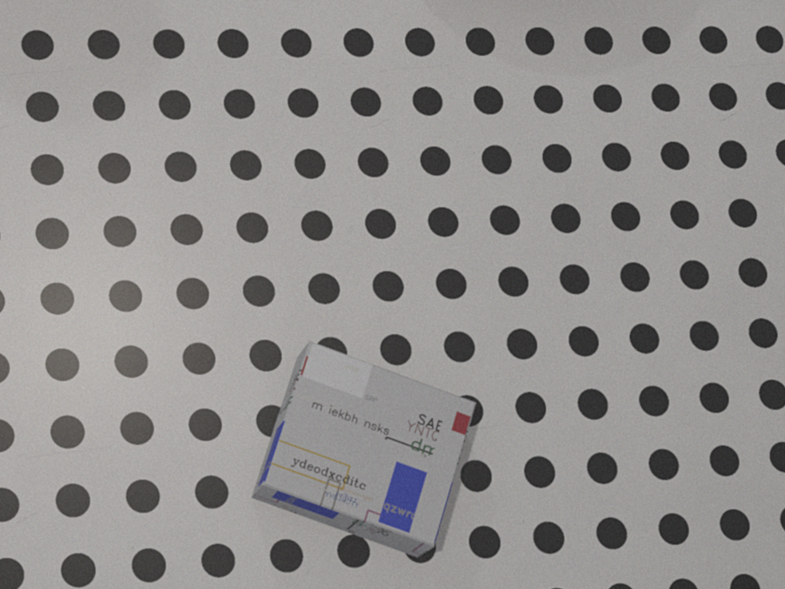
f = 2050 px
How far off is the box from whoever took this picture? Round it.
approx. 93 cm
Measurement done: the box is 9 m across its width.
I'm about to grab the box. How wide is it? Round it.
9 m can't be right. It looks like about 9 cm.
